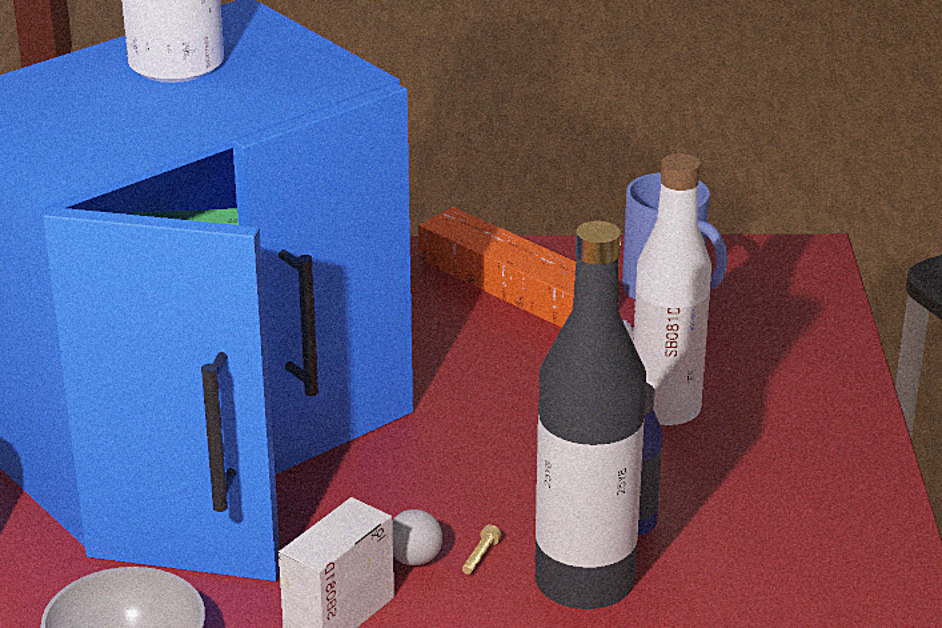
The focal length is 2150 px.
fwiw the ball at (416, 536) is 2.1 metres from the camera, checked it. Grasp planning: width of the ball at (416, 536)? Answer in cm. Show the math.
Distance = 210.0 cm (your figure)
Edges: (393, 537), (441, 537)
Span in pixels = 441 - 393 = 48 px
Physical span = distance · span in pixels / focal length = 210.0 · 48 / 2150 = 4.7 cm
